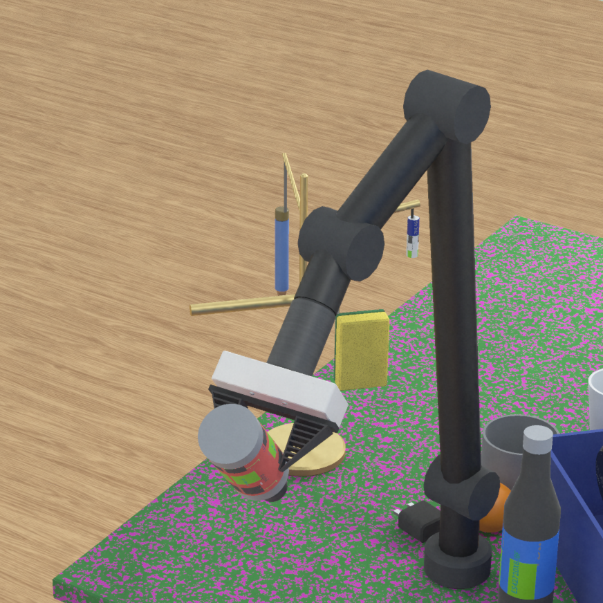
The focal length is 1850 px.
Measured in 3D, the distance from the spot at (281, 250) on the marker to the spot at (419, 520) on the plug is 0.38 m.
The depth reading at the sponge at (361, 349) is 2.04 m.
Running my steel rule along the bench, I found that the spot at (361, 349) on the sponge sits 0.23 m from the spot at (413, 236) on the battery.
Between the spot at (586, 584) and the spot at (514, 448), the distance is 0.29 m.
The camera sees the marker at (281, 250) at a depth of 2.41 m.
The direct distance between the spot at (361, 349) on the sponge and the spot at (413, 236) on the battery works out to 0.23 m.
